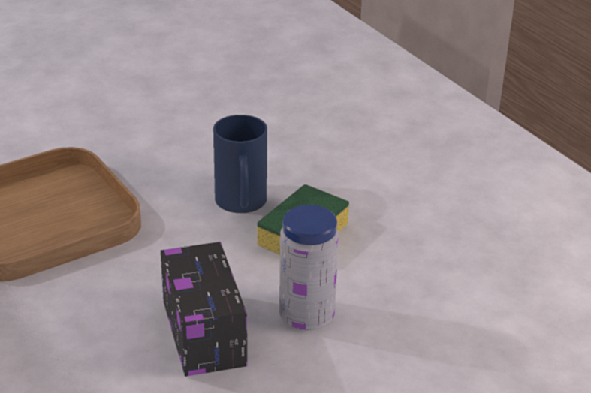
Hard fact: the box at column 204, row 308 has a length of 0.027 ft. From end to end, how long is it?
I think there's been a mix-up: it looks like 0.5 ft, not 0.027 ft.
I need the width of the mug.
0.2 ft.
